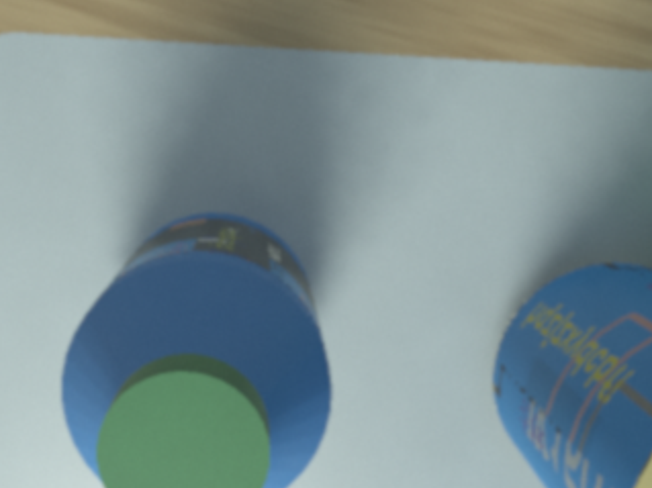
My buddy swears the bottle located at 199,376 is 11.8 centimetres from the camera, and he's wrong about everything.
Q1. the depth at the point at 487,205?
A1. around 30.3 centimetres

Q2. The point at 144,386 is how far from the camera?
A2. around 17.7 centimetres

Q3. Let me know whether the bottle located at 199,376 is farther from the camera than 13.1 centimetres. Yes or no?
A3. yes

